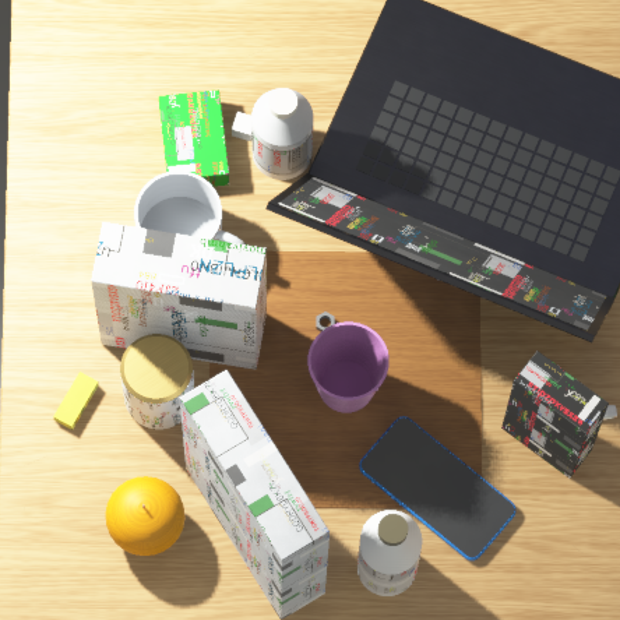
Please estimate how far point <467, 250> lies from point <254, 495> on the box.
0.44 meters

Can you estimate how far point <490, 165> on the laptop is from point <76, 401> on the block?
0.51 meters

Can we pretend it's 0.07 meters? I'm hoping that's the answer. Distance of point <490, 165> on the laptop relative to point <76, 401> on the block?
0.51 meters

